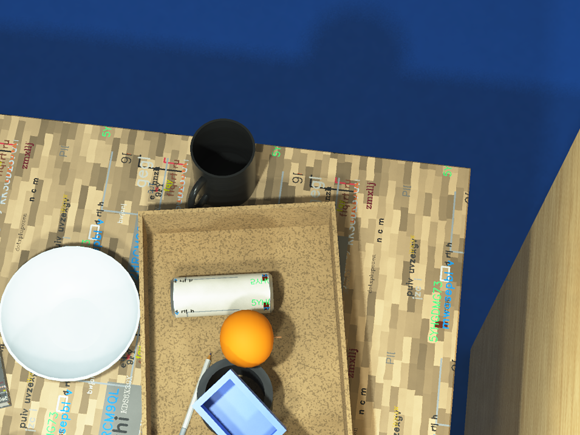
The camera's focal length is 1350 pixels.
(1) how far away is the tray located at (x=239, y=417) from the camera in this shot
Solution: 1.7 meters
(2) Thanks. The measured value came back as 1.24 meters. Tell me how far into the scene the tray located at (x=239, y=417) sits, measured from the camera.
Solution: 1.24 meters
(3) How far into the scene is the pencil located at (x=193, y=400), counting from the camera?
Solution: 1.28 meters
